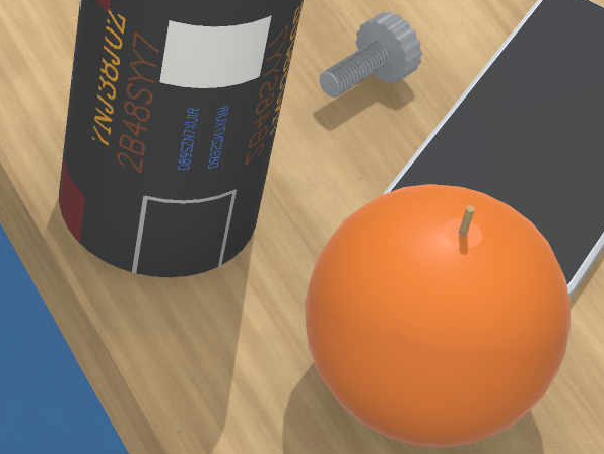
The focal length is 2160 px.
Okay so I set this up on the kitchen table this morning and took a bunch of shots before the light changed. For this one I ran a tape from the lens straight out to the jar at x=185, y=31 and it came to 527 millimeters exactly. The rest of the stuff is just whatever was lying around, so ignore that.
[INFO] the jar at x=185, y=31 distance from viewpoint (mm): 527
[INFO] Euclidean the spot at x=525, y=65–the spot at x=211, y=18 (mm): 175
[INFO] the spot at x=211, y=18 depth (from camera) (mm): 524
